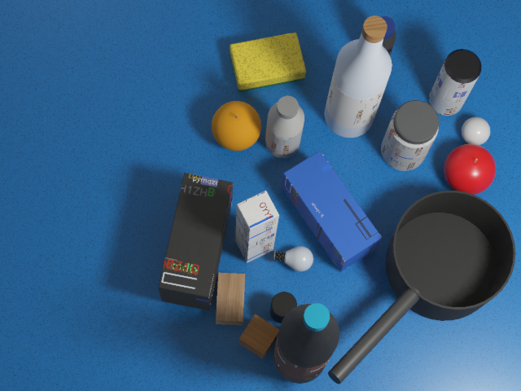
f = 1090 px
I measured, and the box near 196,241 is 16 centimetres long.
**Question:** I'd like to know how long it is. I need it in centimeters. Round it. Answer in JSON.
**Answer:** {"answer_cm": 16}

